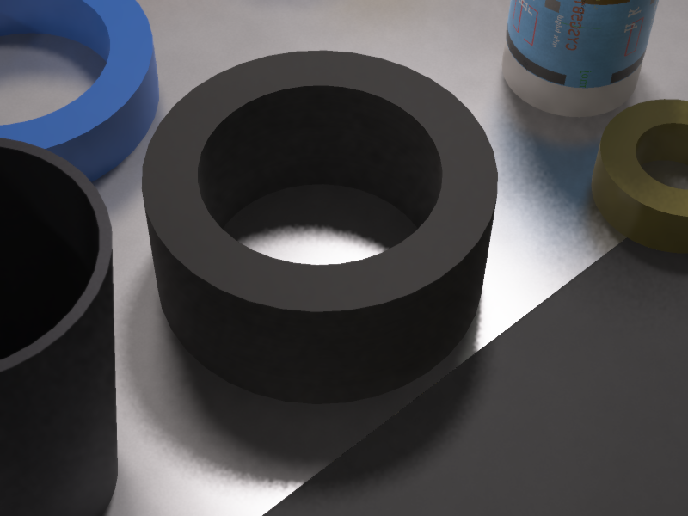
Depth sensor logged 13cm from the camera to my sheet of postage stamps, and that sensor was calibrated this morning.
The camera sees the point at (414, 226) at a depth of 44.8cm.
